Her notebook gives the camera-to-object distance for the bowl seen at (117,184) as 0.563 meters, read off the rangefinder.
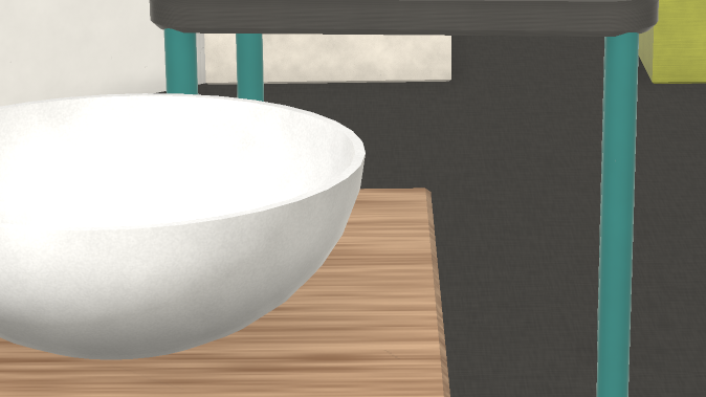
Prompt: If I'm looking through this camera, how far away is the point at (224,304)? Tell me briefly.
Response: That's 0.479 meters.

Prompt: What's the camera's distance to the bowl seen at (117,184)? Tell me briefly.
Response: From what you told me, 0.563 meters.

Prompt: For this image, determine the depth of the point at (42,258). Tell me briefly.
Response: It's 0.461 meters away.

